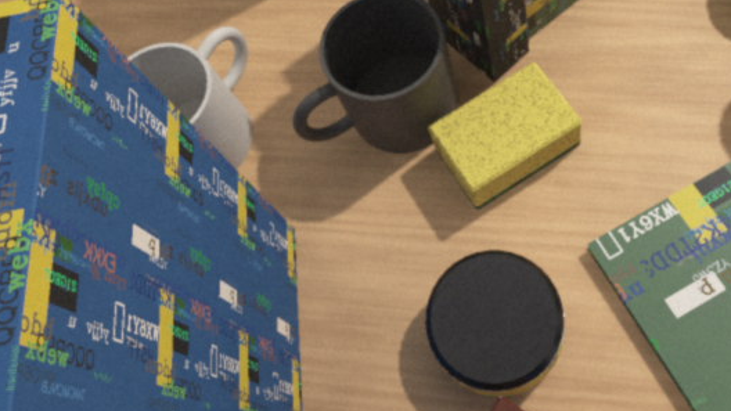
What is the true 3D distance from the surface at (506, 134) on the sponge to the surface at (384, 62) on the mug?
roughly 12.9 cm
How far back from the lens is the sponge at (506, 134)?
The sponge at (506, 134) sits about 53.2 cm away.
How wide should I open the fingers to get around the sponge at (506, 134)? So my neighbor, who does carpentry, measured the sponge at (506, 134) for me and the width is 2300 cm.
Roughly 9 cm. The 2300 cm figure must have the wrong number or unit.
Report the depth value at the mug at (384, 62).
About 61.2 cm.
